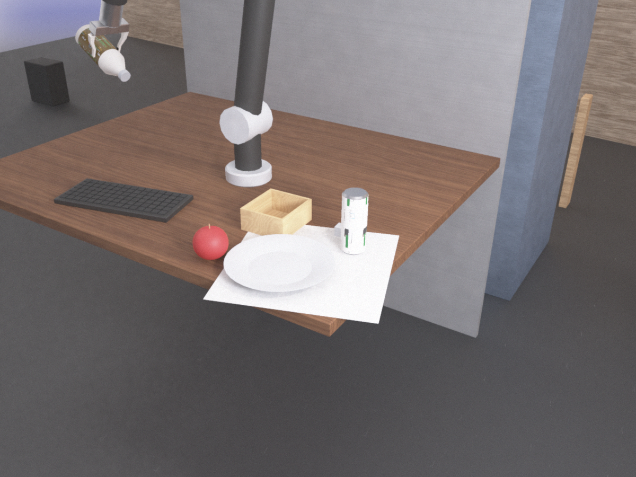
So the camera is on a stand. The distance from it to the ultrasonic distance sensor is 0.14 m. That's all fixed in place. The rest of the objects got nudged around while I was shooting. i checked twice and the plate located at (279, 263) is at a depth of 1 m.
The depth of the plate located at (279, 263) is 1 m.
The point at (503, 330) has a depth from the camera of 1.65 m.
